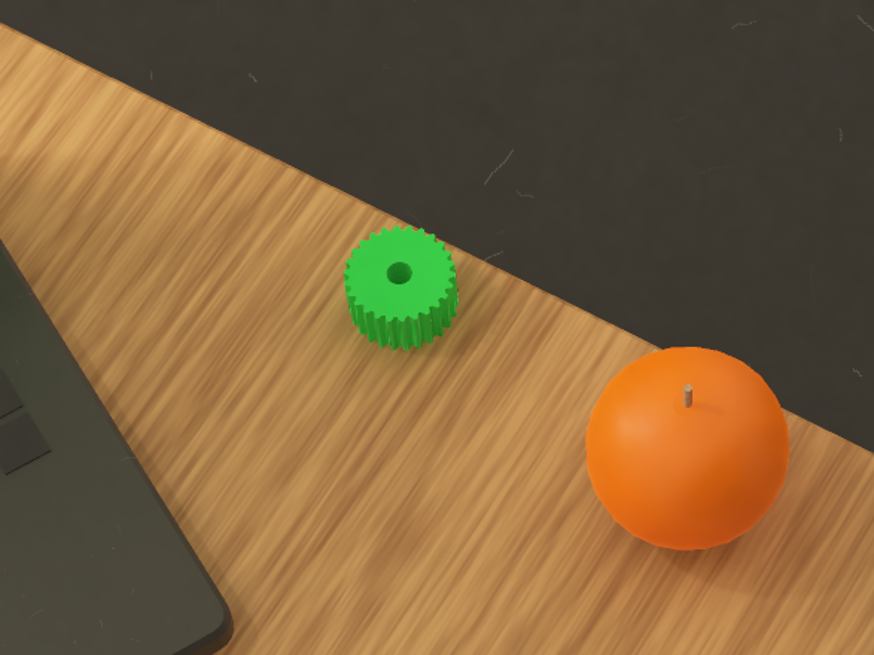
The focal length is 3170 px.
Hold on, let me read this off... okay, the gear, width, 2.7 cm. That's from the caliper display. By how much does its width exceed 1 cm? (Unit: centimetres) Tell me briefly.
Going by the figure you gave, it's 1.7 cm.
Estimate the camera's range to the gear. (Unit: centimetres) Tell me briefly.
That's 77.9 cm.
